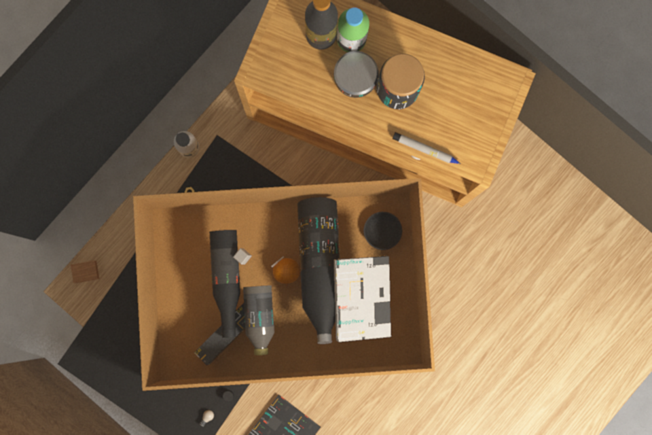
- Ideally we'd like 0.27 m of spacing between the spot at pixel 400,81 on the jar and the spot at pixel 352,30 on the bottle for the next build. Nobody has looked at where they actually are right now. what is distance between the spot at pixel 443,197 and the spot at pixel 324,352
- About 0.44 m.
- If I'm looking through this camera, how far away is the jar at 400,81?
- About 1.94 m.
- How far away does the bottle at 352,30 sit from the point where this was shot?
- About 1.95 m.
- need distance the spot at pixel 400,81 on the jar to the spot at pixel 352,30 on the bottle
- About 0.13 m.
